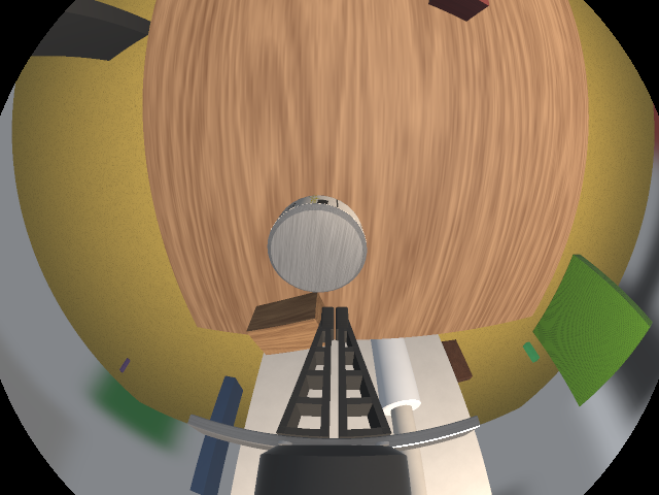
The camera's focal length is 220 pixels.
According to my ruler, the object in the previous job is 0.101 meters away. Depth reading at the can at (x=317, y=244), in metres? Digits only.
0.177
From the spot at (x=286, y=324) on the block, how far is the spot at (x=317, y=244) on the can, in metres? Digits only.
0.09
